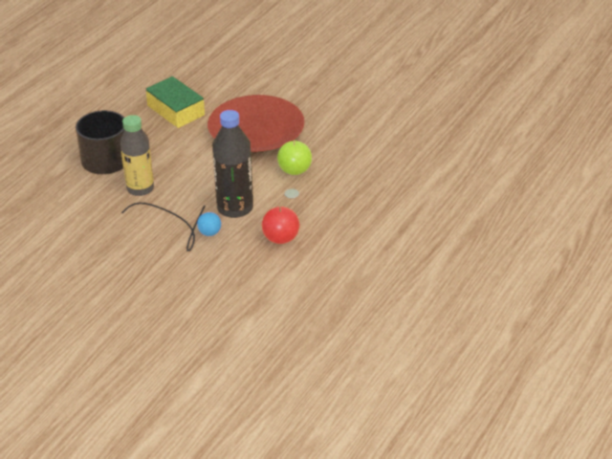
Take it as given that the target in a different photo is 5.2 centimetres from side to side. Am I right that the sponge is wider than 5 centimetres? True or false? true
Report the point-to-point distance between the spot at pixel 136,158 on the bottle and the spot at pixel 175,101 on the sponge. 23 centimetres
